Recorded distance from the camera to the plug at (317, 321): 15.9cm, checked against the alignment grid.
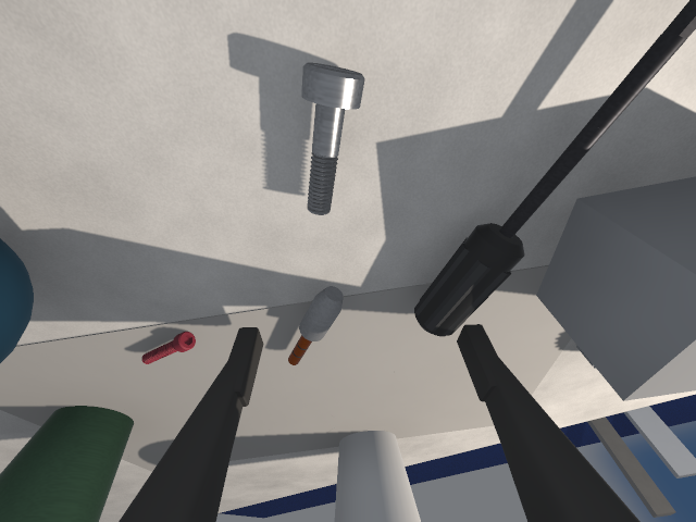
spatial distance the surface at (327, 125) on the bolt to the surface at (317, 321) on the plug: 10.6cm
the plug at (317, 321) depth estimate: 15.9cm
